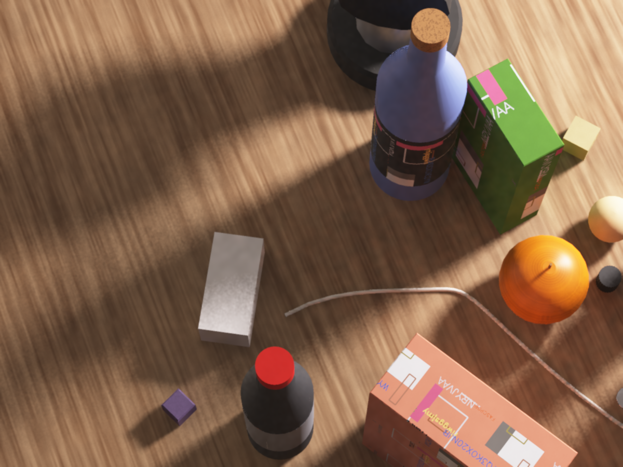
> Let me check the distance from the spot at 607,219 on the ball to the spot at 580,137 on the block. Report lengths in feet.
~0.3 ft.
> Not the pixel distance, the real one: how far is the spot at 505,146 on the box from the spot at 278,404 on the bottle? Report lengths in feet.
~1 ft.
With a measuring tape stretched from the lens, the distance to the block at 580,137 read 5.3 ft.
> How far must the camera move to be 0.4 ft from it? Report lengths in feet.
4.9 ft.
